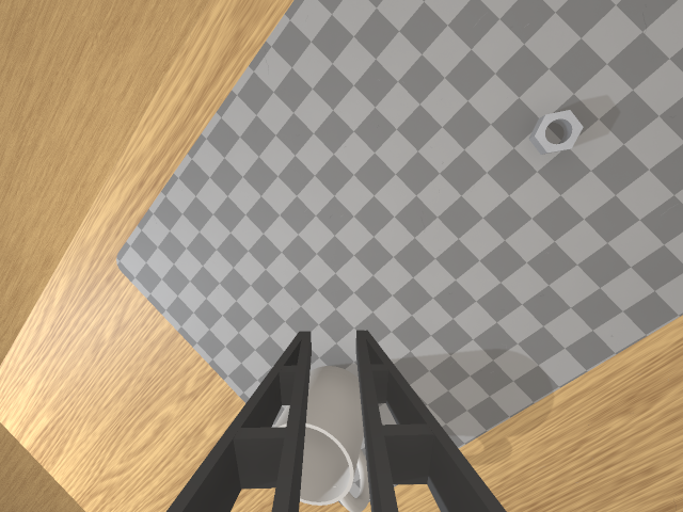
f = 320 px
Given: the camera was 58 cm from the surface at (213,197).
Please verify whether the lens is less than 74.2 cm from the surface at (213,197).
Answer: Yes
